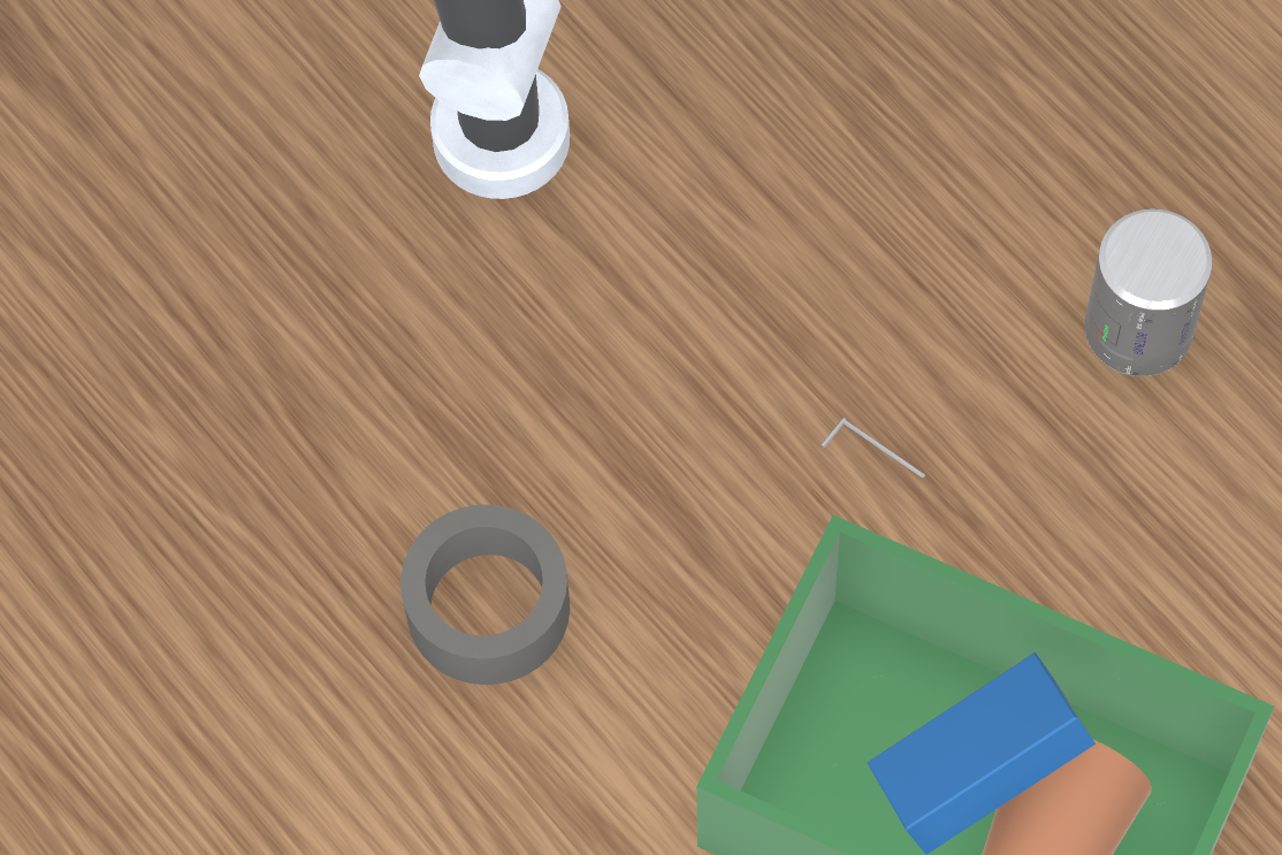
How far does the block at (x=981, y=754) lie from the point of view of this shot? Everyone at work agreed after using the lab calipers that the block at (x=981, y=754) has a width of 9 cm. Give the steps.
Actual span ~ 9.0 cm, as given
Edges: (949, 707), (1010, 800)
Span in the image = sqrt((1010 - 949)**2 + (800 - 707)**2) = 111 px
Focal length ~ 3640 px
Distance from the camera = focal length * actual span / span in the image = 3640 * 9.0 / 111 = 295.1 cm
